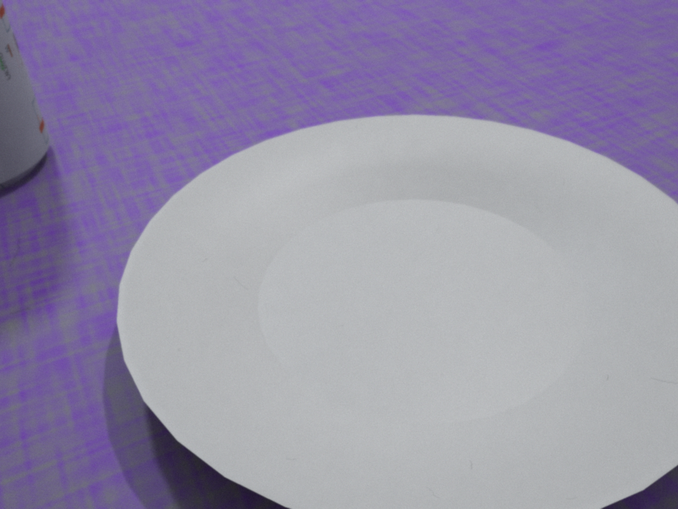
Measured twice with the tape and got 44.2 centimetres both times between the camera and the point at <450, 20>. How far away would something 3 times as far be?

132.6 centimetres

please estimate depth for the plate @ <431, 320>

Approx. 22.4 centimetres

